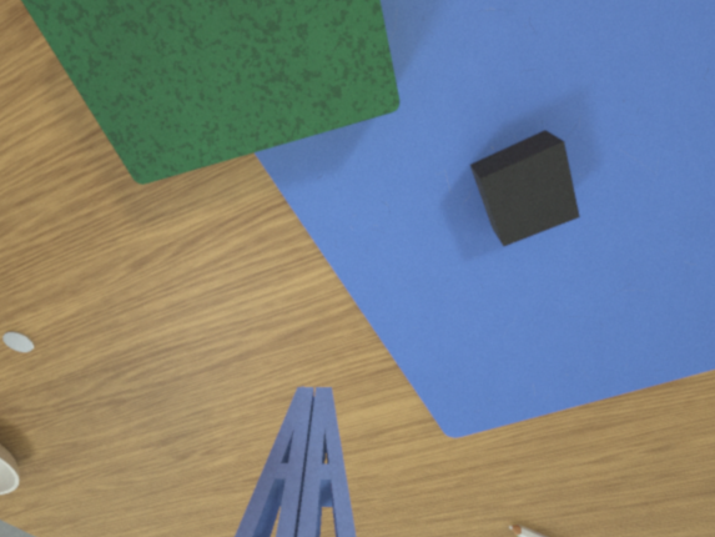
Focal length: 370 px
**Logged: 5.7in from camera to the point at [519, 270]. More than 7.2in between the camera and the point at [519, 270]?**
Nope

